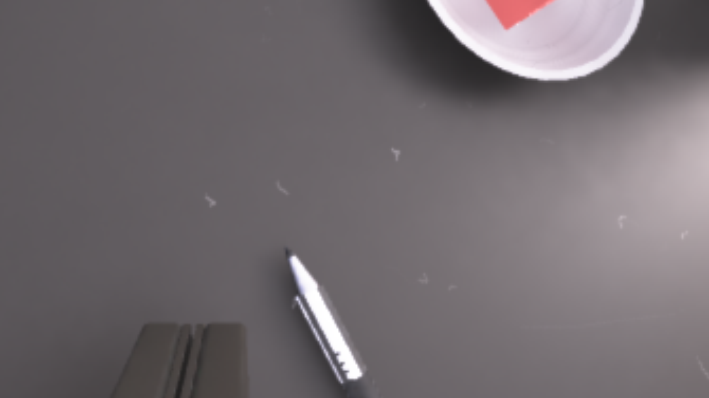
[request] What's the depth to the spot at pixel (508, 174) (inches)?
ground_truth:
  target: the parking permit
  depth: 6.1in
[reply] 9.8
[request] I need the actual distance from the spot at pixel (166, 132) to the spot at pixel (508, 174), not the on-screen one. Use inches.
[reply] 4.3
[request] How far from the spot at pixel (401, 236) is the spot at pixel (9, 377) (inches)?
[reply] 4.5
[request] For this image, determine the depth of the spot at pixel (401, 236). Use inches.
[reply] 9.2
